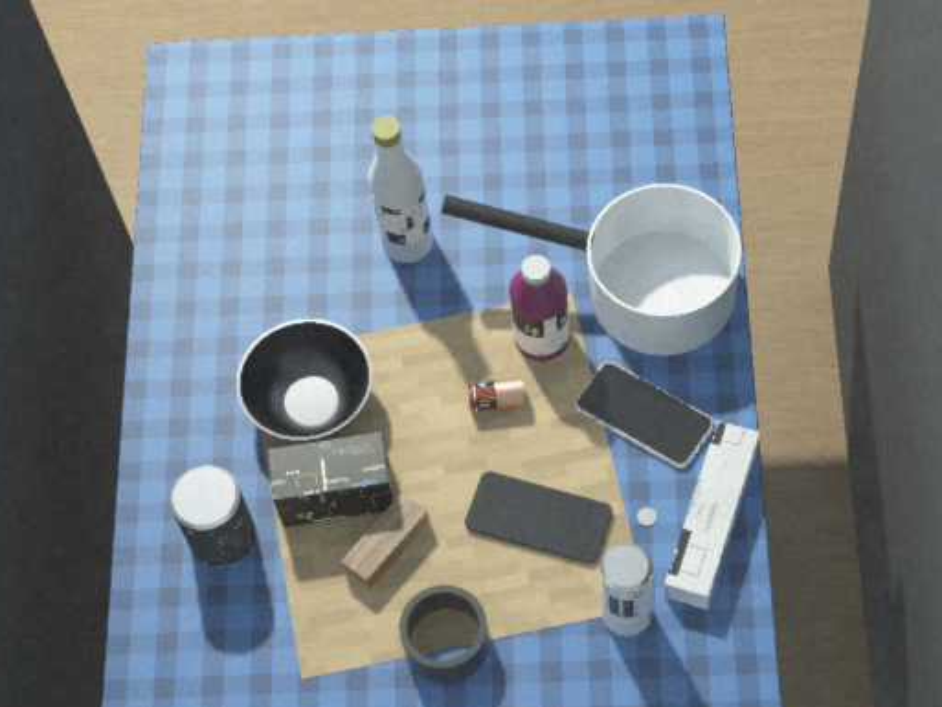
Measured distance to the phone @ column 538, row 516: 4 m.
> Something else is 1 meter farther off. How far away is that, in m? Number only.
5
